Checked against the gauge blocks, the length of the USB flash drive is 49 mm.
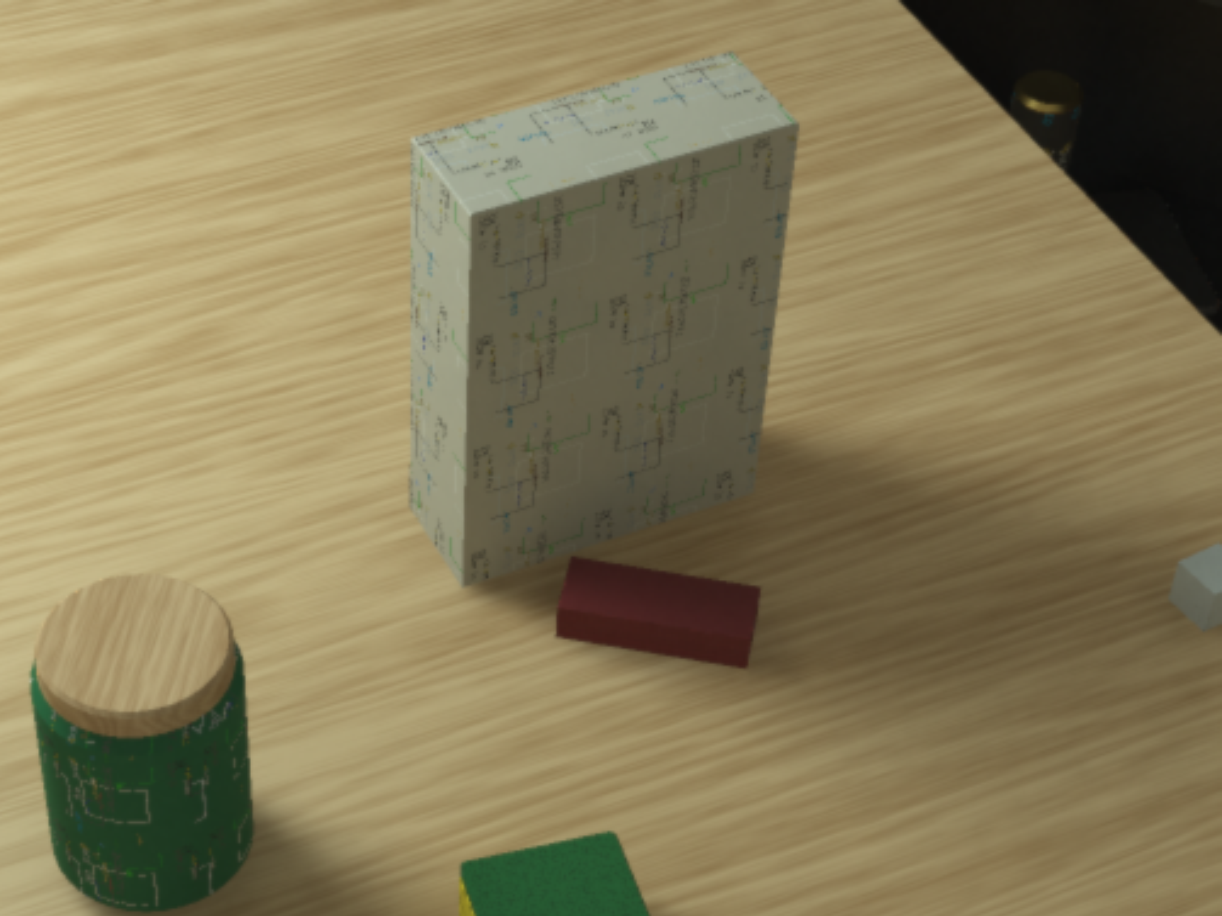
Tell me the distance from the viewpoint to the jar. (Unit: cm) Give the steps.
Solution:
Actual span ≈ 14.3 cm
Edge pixels: (131, 574), (150, 909)
Span in pixels = √((150 - 131)² + (909 - 574)²) = 336 px
Focal length ≈ 2780 px
Distance from the camera = focal length · actual span / span in pixels = 2780 · 14.3 / 336 = 118.3 cm
